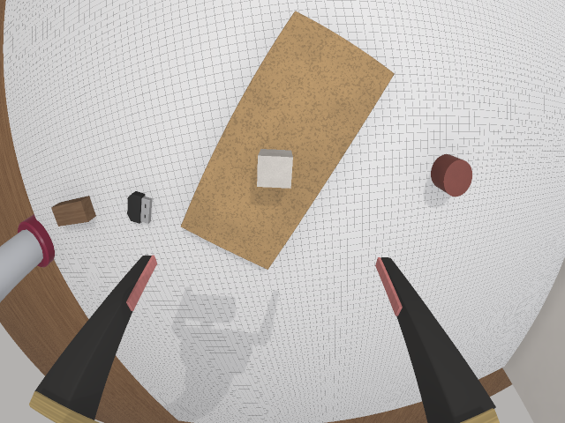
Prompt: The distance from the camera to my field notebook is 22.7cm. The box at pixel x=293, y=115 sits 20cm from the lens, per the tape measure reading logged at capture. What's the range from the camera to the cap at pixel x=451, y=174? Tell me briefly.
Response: The depth of the cap at pixel x=451, y=174 is 21.1cm.

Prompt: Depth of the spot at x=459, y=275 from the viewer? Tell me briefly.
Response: The z-distance from the camera to the spot at x=459, y=275 is 29.3cm.

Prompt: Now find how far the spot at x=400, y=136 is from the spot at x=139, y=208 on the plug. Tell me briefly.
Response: Going straight from the spot at x=139, y=208 on the plug to the spot at x=400, y=136 covers 27cm.

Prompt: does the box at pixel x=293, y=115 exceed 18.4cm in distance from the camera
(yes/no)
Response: yes

